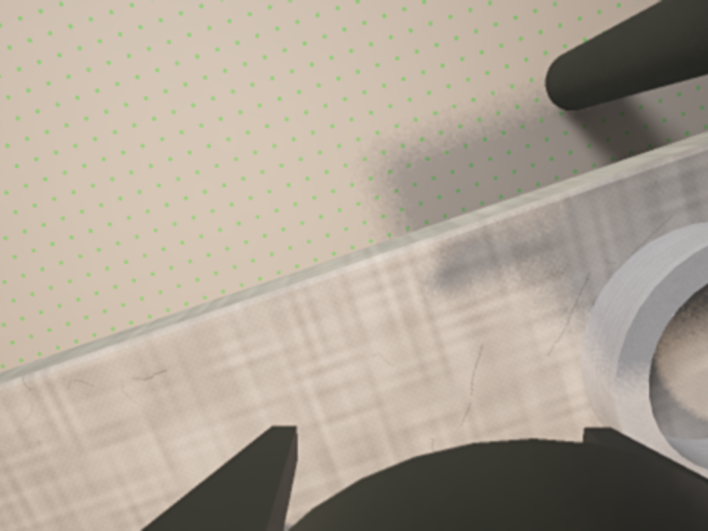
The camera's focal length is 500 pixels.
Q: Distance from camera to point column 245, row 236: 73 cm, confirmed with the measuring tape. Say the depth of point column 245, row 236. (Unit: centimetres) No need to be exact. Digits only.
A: 73
